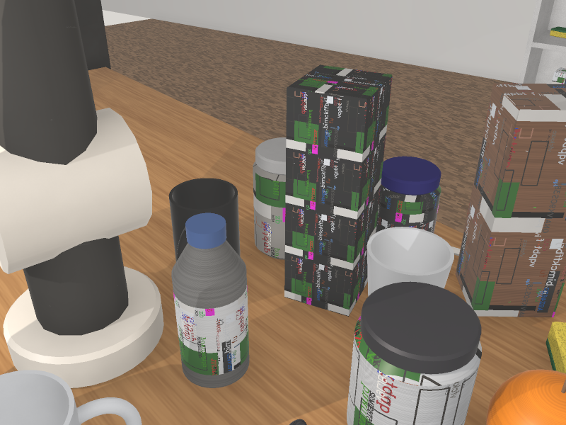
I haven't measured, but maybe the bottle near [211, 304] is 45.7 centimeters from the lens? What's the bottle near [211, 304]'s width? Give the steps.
Distance ≈ 44.2 cm
Edge pixels: (175, 304), (247, 296)
Apparent size = √((247 − 175)² + (304 − 296)²) = 72 px
Focal length ≈ 570 px
Actual size = distance × apparent size ÷ focal length = 44.2 × 72 ÷ 570 = 5.6 cm
